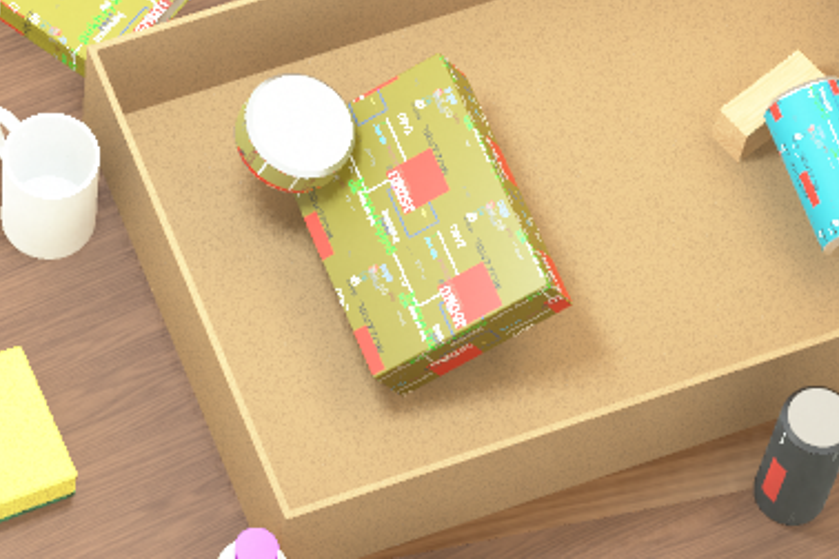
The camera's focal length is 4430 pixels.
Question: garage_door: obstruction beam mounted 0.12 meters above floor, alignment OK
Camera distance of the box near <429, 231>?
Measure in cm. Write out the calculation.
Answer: Physical size ≈ 15.1 cm
Opposite edges: (328, 267), (514, 180)
Size in the image = √((514 − 328)² + (267 − 180)²) = 205 px
Depth = focal length × physical size / size in the image = 4430 × 15.1 / 205 = 326.3 cm
